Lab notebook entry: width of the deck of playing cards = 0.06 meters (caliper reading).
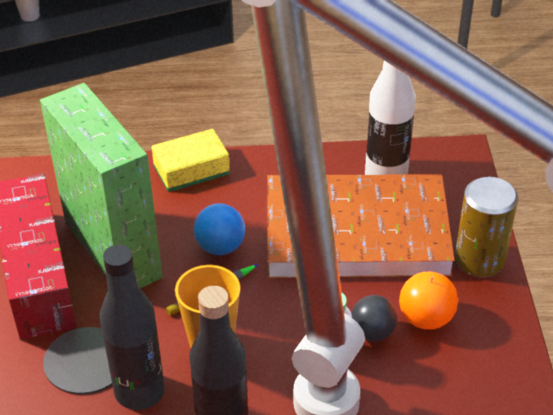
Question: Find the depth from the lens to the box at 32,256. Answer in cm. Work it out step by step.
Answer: Physical span: about 7.0 cm
Opposite edges: (2, 262), (60, 249)
Apparent span = sqrt((60 - 2)^2 + (262 - 249)^2) = 59 px
Focal length: about 1160 px
Distance = focal length * physical span / apparent span = 1160 * 7.0 / 59 = 137.6 cm
